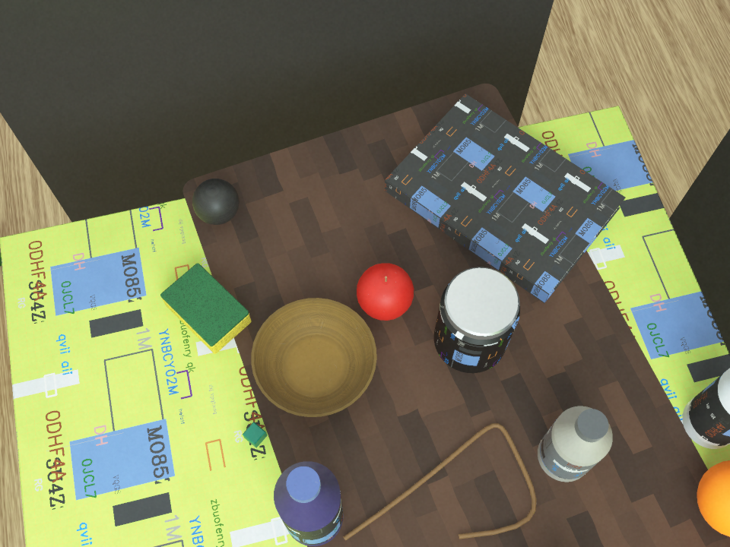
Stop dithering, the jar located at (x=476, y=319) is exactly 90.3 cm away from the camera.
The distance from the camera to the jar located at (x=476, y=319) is 90.3 cm.
